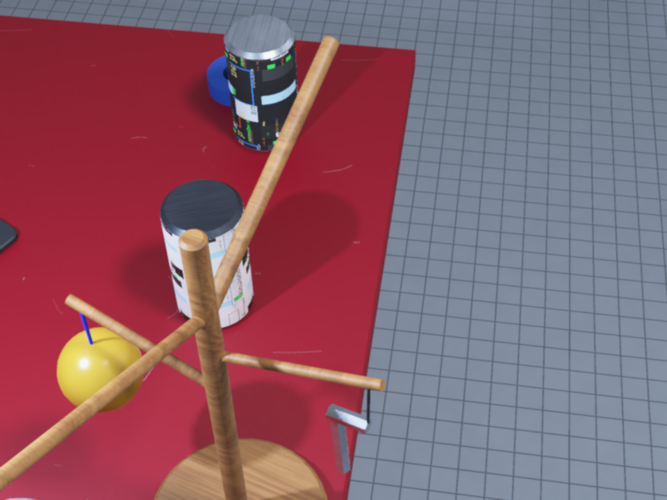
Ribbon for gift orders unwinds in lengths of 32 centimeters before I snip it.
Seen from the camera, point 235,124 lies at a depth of 104 centimeters.
